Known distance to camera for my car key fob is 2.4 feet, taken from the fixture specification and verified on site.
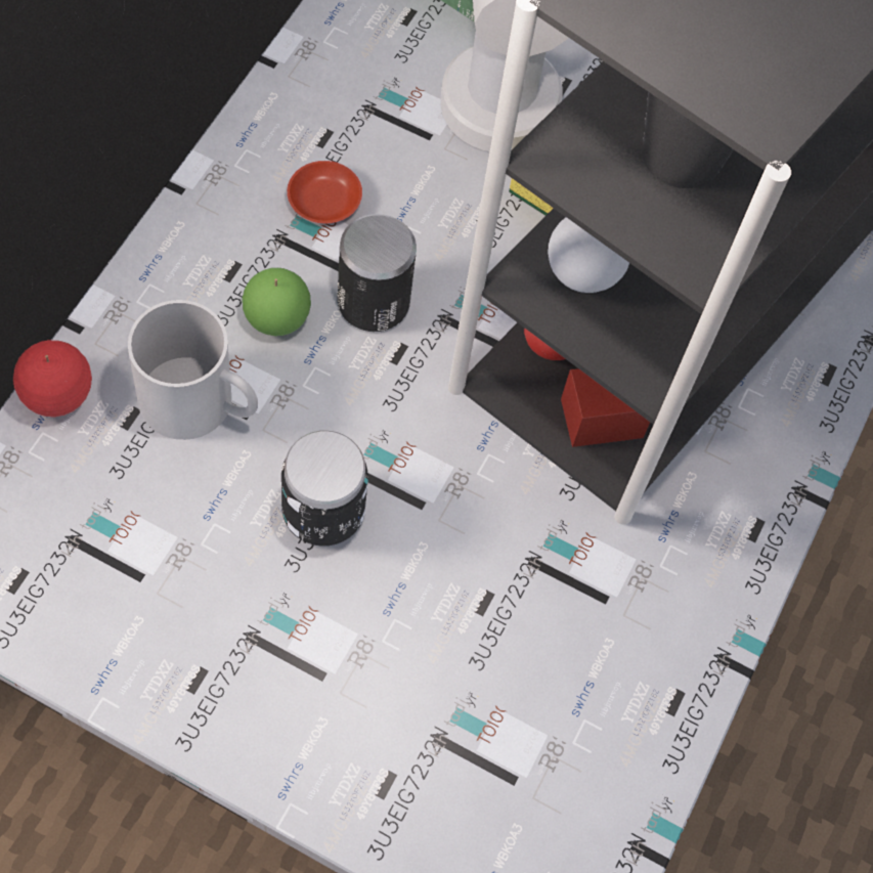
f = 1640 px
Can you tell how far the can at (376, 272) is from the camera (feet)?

~5.1 feet

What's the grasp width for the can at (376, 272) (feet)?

~0.2 feet

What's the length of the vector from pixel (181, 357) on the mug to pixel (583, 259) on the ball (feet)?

~1.4 feet

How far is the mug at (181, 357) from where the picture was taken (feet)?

~5.3 feet

